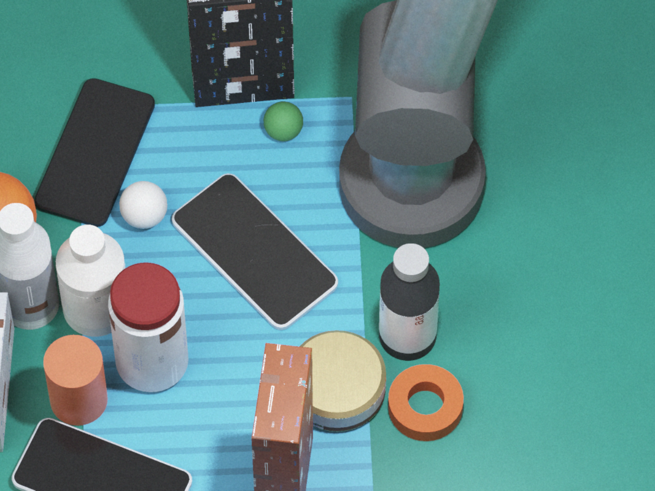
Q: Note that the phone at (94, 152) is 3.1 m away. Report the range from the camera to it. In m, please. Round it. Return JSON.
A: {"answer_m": 3.1}
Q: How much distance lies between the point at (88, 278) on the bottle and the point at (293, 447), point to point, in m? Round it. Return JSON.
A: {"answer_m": 0.3}
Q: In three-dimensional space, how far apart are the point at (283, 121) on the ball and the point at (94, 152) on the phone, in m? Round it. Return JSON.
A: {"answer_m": 0.2}
